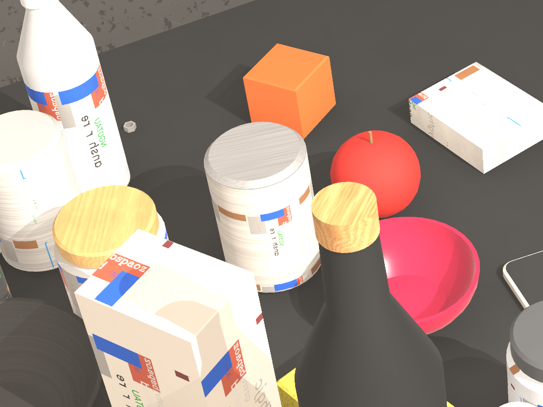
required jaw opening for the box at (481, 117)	95 millimetres
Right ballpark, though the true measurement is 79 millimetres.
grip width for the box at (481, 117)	79 millimetres
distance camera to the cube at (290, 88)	927 millimetres
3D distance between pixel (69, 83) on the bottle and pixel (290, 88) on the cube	154 millimetres
